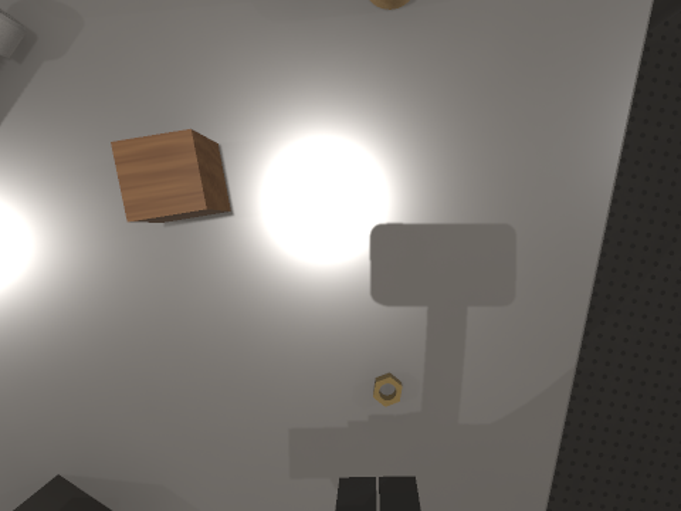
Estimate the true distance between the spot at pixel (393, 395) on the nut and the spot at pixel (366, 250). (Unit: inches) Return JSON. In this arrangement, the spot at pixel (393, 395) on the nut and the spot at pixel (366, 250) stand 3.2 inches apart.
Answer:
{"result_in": 3.2}
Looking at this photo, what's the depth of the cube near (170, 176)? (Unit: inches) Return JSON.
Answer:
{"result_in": 8.4}
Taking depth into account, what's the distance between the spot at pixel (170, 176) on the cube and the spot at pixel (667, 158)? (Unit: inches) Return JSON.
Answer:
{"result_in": 58}
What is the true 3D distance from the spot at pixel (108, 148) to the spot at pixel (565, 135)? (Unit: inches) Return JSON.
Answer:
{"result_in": 9.7}
